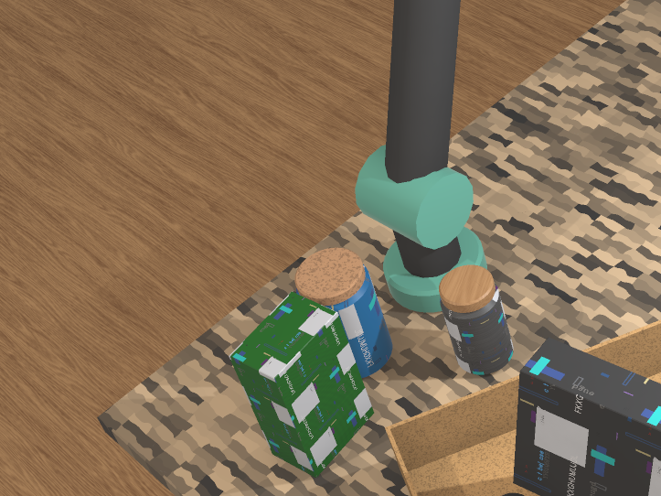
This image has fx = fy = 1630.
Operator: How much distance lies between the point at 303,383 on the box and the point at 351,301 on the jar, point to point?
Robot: 0.12 metres
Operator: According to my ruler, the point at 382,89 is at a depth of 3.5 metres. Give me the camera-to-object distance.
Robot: The camera is 3.5 metres from the point at 382,89.
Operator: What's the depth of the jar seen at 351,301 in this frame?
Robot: That's 1.81 metres.
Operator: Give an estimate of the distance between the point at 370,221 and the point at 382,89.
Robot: It comes to 1.45 metres.
